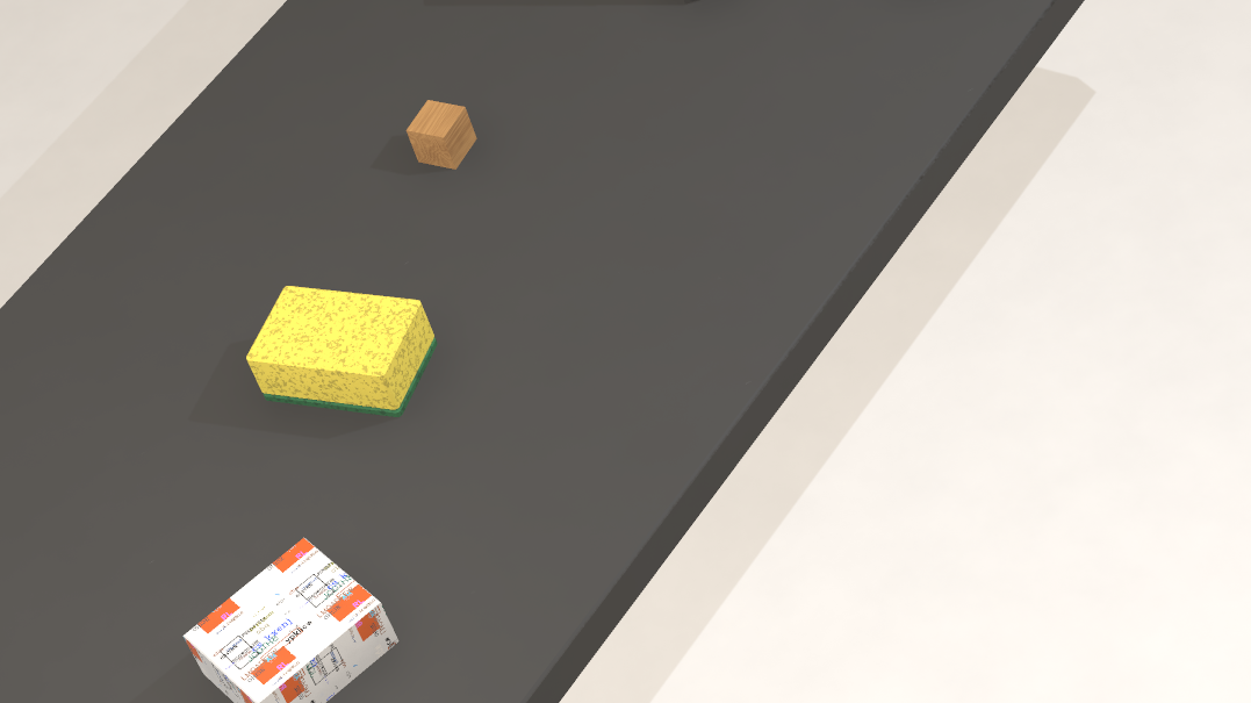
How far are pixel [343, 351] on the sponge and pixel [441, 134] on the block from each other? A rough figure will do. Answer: 0.2m
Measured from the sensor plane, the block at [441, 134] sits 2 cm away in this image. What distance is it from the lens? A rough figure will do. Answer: I think there's been a mix-up: it looks like 2m, not 2 cm.
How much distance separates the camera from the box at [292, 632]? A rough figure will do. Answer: 1.8m
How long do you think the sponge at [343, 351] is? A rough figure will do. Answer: 0.1m
